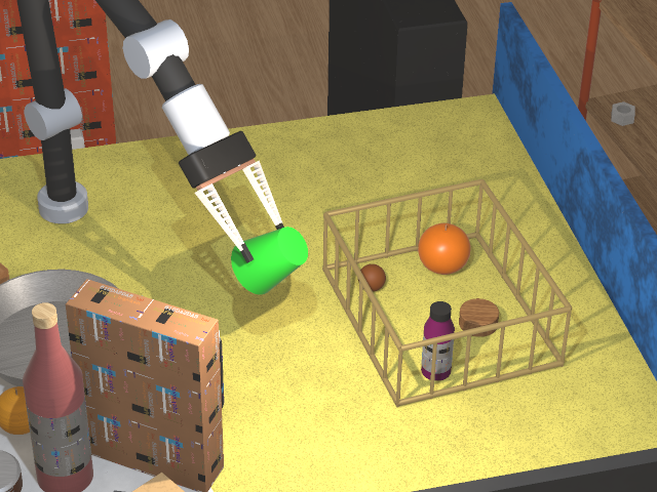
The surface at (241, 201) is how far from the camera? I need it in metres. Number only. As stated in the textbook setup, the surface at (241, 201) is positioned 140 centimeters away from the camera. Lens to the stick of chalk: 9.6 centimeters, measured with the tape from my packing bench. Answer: 1.4
